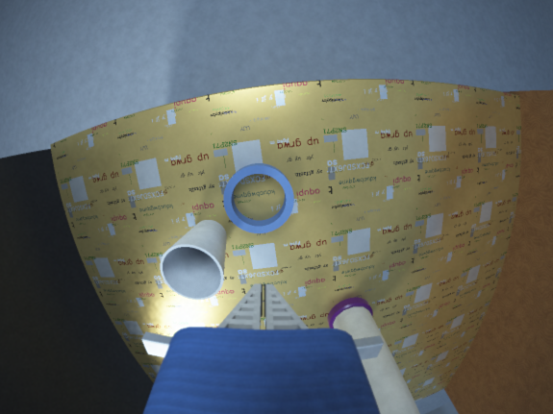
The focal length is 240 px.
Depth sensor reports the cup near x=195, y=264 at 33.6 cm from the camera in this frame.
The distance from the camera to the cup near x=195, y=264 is 33.6 cm.
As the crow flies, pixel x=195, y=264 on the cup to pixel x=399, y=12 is 167.8 cm.
